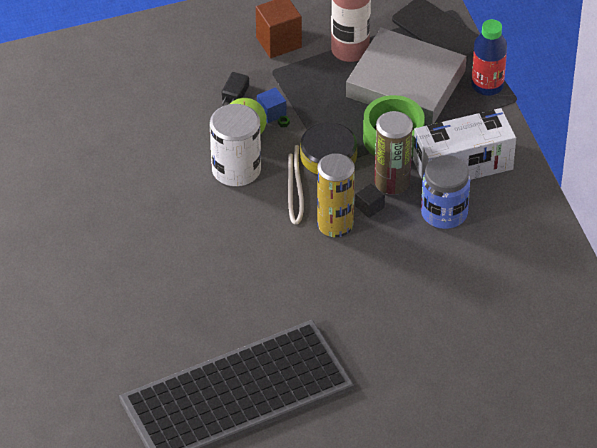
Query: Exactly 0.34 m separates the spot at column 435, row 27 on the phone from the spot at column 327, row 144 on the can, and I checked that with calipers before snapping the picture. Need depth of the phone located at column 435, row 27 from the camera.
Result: 4.18 m
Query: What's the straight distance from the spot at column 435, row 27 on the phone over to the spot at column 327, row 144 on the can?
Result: 0.34 m
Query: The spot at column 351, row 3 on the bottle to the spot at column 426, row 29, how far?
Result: 0.19 m
